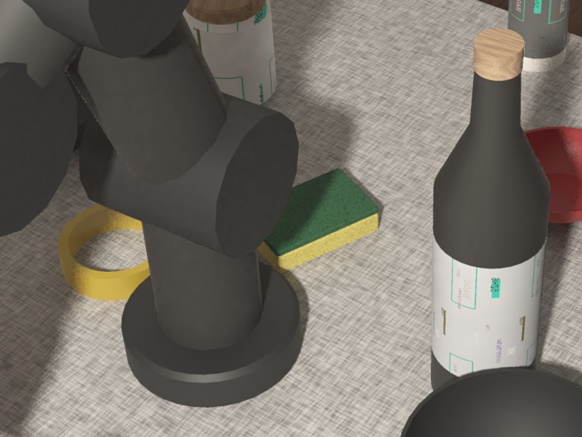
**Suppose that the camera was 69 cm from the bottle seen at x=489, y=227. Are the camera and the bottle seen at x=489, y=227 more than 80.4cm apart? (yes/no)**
no

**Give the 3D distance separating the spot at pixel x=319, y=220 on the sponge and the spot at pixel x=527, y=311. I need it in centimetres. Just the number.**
18.3

